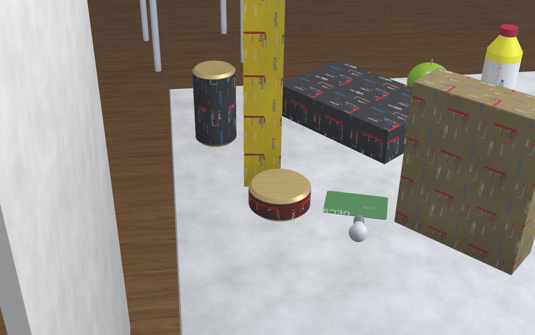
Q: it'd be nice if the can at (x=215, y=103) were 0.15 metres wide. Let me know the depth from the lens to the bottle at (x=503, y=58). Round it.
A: 1.13 metres
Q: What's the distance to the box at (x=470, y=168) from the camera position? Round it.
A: 0.77 metres
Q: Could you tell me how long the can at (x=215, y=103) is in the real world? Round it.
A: 0.13 metres
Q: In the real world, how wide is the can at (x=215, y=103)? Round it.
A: 0.06 metres
